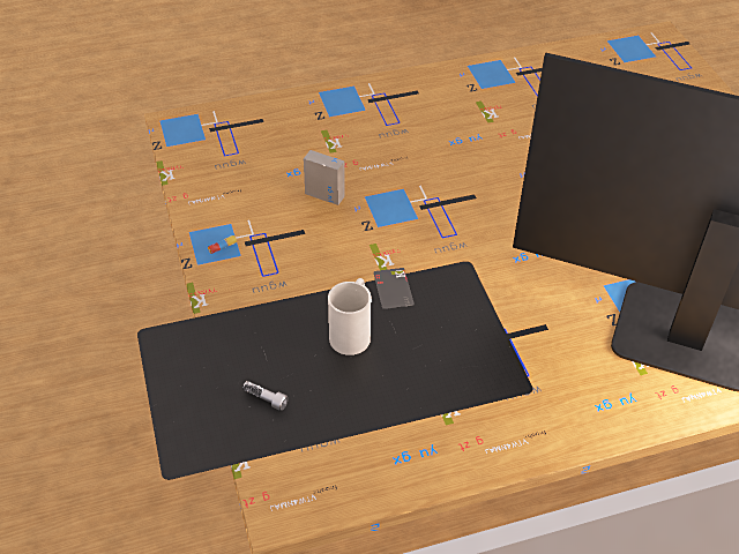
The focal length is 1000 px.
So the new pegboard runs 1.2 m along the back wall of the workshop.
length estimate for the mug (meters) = 0.1
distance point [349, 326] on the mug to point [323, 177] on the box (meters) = 0.4
